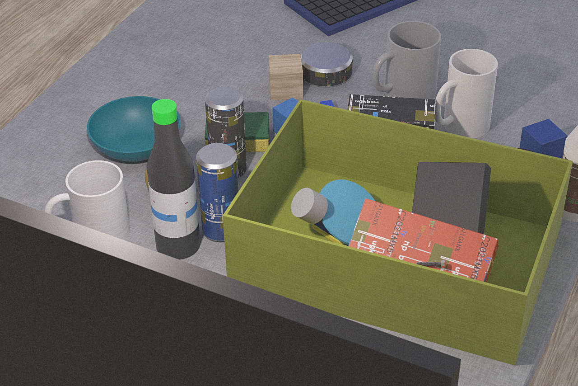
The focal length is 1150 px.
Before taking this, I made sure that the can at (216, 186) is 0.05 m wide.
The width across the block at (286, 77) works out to 0.05 m.
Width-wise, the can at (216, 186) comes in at 0.05 m.
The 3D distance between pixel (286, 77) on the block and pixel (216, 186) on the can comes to 0.33 m.
